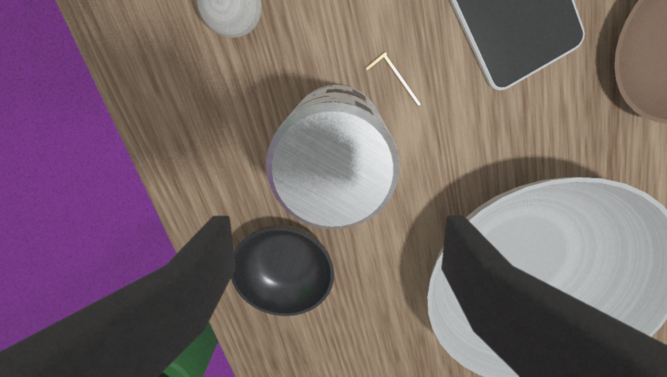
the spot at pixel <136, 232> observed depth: 49.1in
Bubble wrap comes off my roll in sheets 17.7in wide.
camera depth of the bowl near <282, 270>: 13.5in
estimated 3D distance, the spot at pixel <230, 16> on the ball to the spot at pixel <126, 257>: 51.3in
